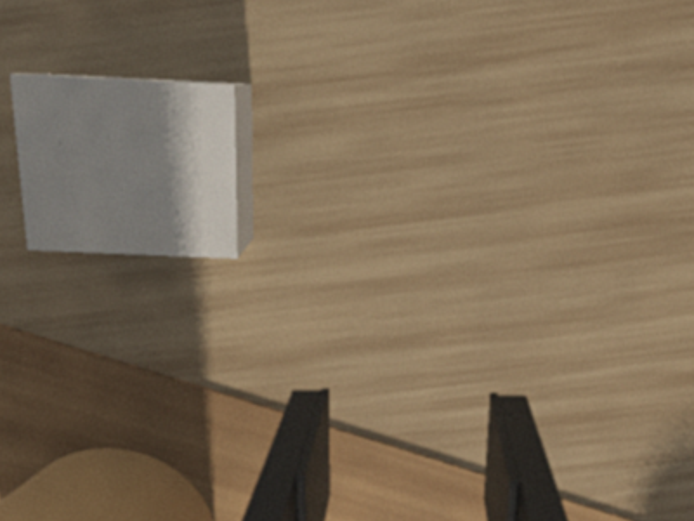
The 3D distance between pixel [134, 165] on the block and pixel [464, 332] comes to 8.8 centimeters.
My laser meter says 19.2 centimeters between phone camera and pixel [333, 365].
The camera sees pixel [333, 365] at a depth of 19.2 centimeters.
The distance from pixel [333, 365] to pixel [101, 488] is 6.2 centimeters.
